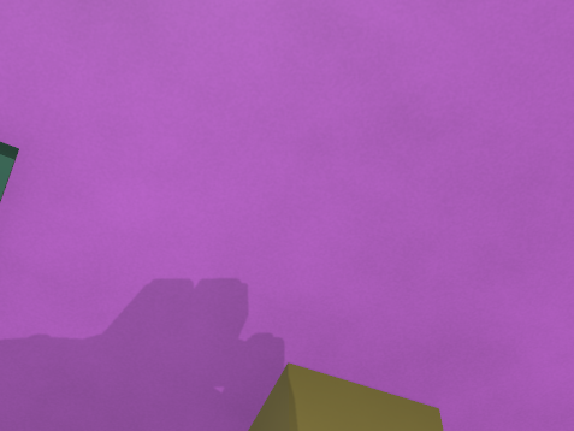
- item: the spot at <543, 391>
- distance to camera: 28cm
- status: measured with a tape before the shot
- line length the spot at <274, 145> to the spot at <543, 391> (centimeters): 12.1
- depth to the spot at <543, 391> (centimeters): 28
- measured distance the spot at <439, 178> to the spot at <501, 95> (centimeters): 2.7
